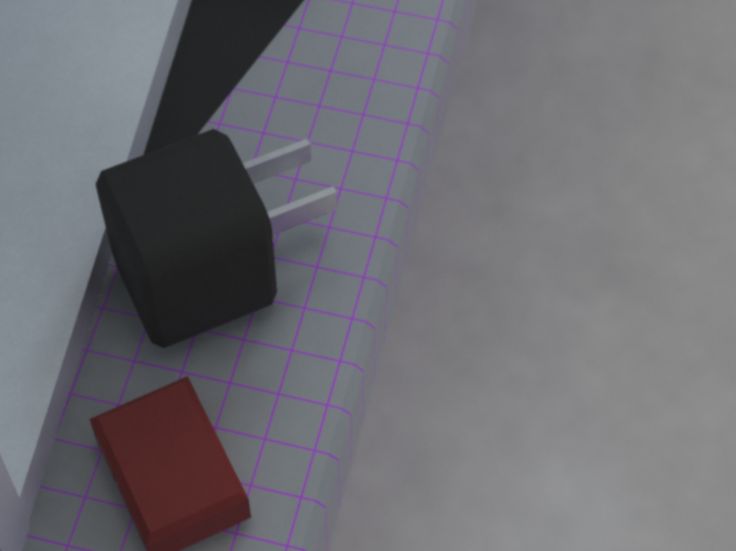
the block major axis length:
3 cm
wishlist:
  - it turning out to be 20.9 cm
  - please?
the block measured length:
3 cm
